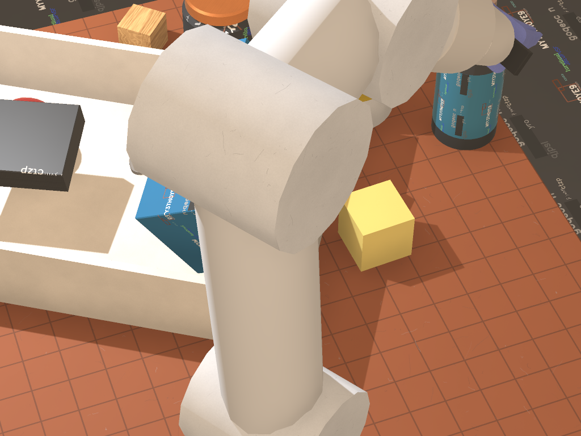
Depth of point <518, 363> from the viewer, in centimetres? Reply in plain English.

Approximately 124.7 cm.

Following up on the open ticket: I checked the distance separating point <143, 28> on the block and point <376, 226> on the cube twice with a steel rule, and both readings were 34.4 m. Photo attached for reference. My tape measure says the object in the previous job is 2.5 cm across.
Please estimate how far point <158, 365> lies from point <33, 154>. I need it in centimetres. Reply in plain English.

About 21.5 cm.

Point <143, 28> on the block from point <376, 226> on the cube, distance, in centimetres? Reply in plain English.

34.4 m can't be right. It looks like about 34.4 cm.

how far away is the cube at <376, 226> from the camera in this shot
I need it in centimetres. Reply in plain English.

Approximately 128 cm.

